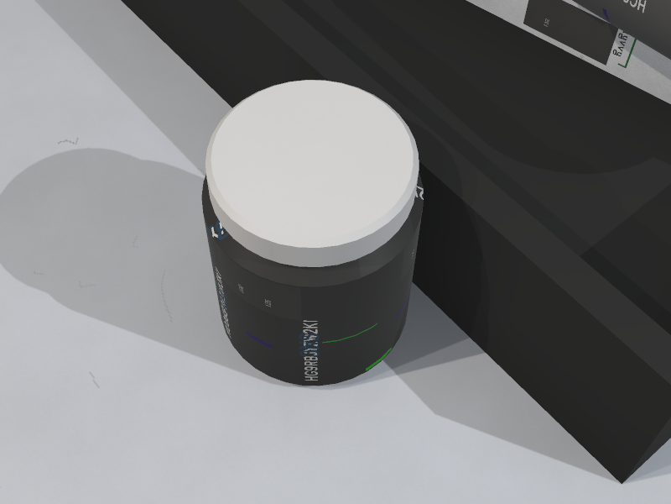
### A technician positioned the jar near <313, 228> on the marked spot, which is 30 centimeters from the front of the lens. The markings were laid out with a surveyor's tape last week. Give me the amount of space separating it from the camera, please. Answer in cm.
30

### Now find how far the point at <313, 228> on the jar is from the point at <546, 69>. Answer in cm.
21.5

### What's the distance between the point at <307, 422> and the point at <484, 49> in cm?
20.9

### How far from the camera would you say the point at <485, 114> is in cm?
45.2

